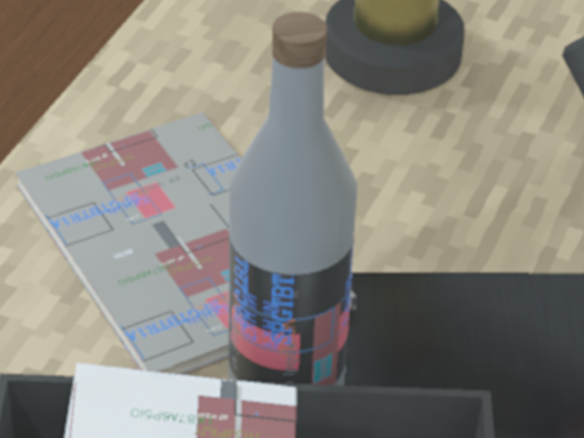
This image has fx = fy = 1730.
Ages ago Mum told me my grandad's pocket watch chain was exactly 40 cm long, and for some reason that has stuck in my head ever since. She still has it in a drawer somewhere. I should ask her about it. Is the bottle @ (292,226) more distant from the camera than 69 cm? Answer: Yes
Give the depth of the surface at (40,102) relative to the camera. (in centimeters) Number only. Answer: 281
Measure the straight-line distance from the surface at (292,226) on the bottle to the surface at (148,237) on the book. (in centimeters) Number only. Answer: 27
